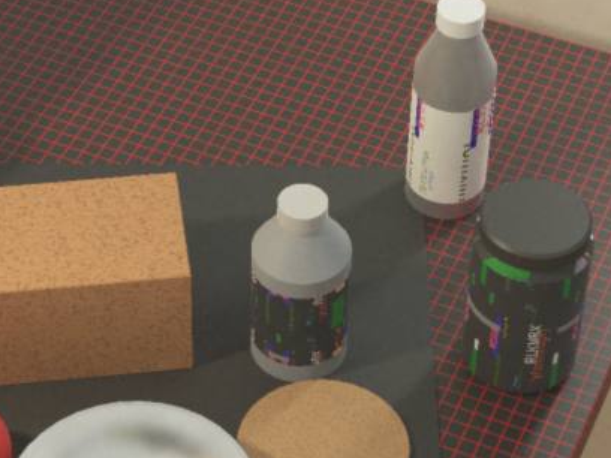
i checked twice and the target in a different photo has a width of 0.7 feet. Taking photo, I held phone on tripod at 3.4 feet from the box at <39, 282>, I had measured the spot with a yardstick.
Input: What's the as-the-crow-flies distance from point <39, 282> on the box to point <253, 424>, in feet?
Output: 0.4
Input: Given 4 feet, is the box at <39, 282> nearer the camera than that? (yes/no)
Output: Yes
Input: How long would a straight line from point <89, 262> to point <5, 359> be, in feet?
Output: 0.2
